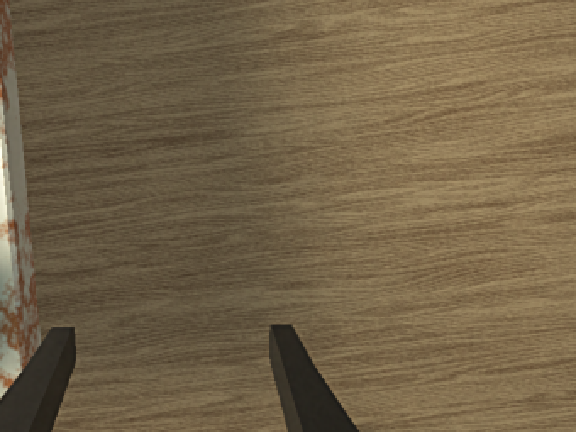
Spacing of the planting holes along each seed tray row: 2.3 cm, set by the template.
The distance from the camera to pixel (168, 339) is 105.6 cm.
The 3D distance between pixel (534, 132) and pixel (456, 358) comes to 47.9 cm.
